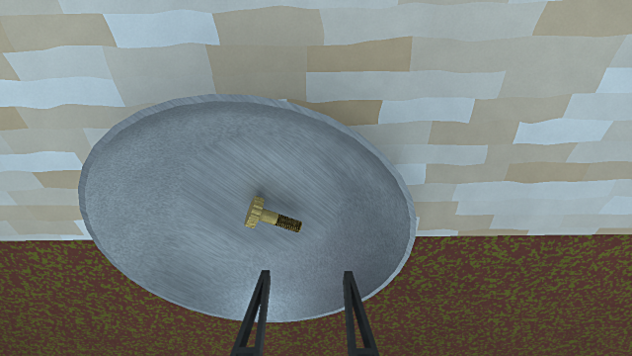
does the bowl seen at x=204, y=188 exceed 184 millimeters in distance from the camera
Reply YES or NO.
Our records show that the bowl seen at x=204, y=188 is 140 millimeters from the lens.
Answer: NO.
